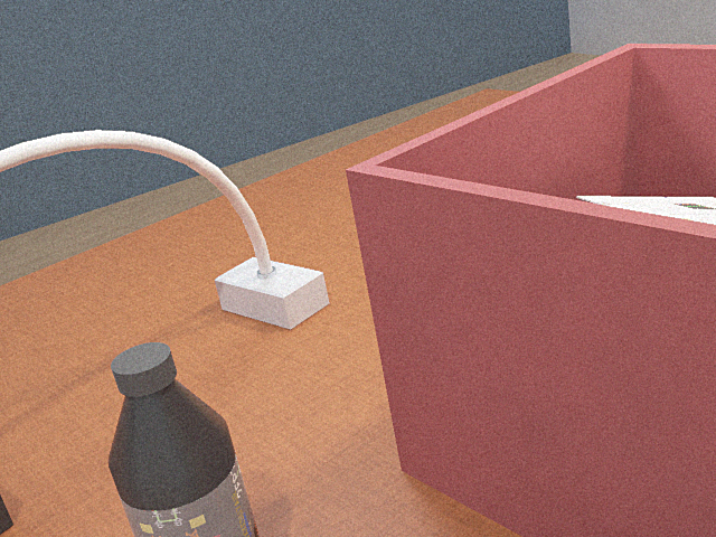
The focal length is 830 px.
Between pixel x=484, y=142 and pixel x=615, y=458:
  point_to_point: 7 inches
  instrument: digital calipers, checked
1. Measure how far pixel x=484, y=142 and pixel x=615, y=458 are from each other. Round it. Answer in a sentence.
It comes to 7 inches.
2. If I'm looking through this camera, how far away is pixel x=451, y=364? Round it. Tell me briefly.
15 inches from the camera.
